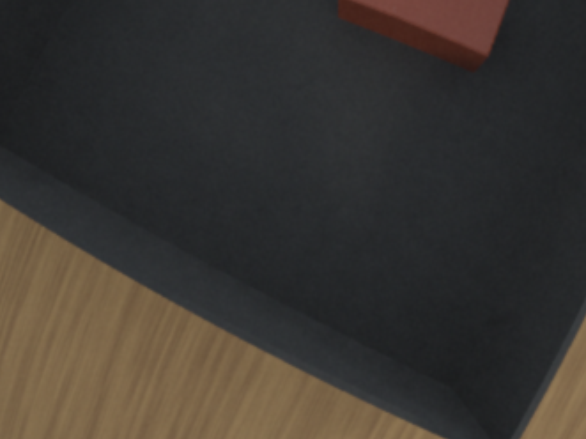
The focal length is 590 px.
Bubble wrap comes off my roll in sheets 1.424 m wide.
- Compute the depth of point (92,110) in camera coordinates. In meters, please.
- Point (92,110) is at a depth of 0.215 m.
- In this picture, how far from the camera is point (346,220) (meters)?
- Point (346,220) sits 0.207 m from the camera.
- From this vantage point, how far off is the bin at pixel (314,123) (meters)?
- The distance between the lens and the bin at pixel (314,123) is 0.208 m.
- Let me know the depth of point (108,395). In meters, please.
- The camera is separated from point (108,395) by 0.215 m.
